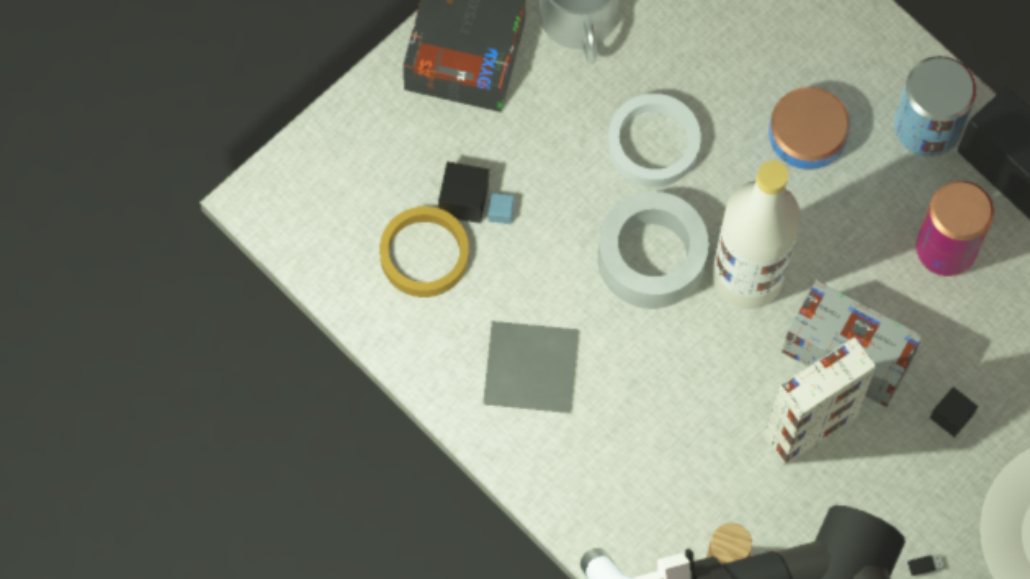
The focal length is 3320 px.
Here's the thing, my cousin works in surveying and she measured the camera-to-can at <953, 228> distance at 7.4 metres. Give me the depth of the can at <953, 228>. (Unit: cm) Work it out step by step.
Distance ≈ 740.0 cm (your figure)
There's nothing to calculate: the depth is 740.0 cm.
